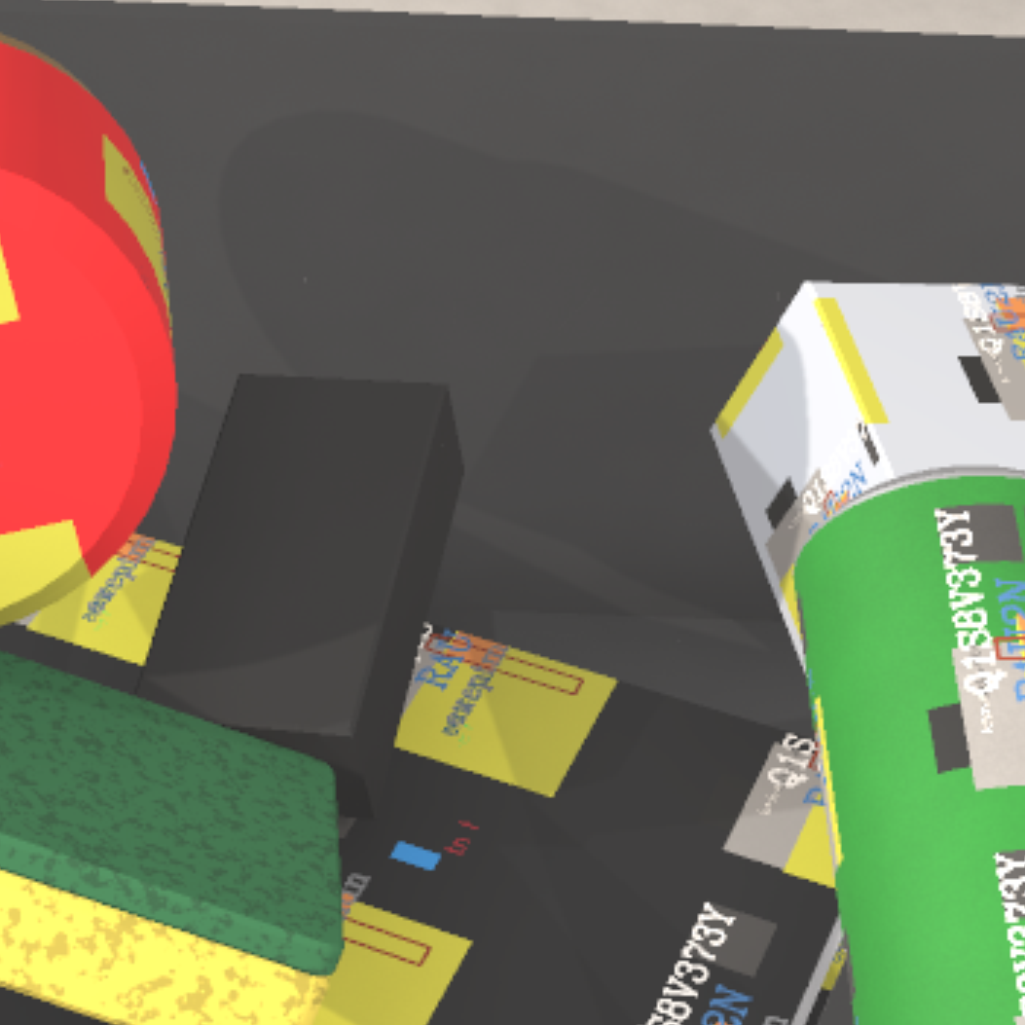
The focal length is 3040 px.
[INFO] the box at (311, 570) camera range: 56.3 centimetres
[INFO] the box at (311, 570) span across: 4.7 centimetres
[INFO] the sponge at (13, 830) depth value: 47.6 centimetres
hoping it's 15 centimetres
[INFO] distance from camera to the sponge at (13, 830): 47.6 centimetres
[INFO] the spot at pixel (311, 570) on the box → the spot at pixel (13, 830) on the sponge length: 10.8 centimetres
